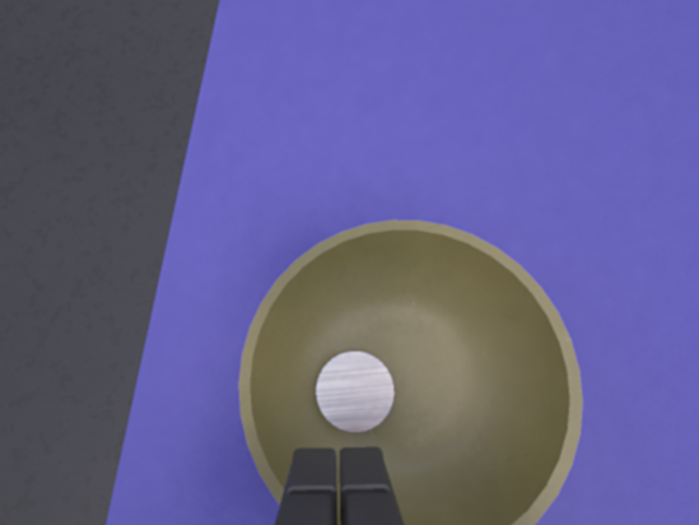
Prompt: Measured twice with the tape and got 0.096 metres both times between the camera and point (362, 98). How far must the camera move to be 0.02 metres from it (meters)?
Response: That would be 0.076 metres.

